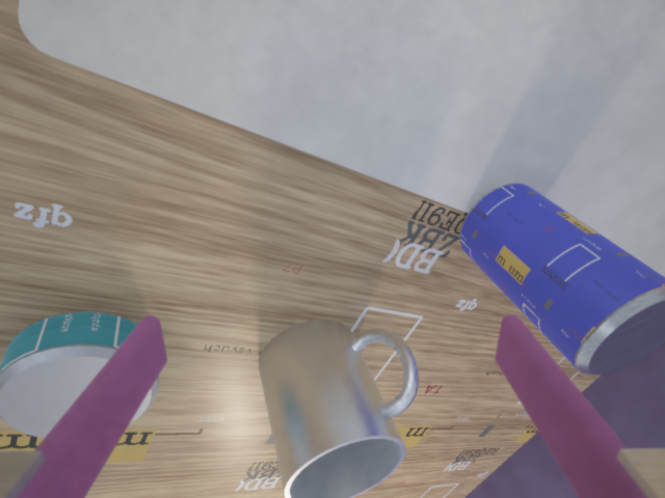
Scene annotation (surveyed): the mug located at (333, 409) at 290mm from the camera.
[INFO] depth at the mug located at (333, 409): 290mm.
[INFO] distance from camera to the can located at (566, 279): 254mm.
